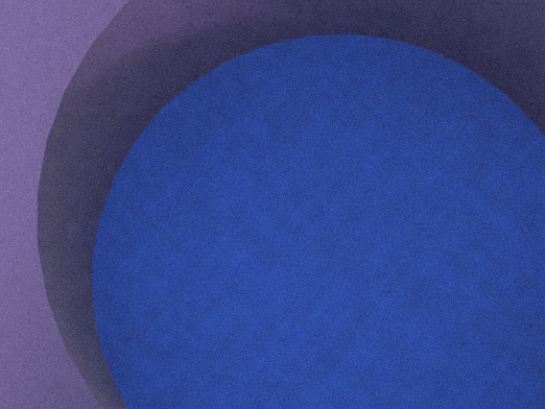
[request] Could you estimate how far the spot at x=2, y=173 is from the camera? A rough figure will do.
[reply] 7 inches
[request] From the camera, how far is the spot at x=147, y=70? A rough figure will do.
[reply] 8 inches
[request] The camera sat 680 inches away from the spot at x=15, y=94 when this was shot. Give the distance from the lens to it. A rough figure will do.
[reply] It looks closer to 7 inches, so I'd double-check that 680 inches.
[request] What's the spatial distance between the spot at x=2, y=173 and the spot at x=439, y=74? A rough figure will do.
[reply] 3 inches
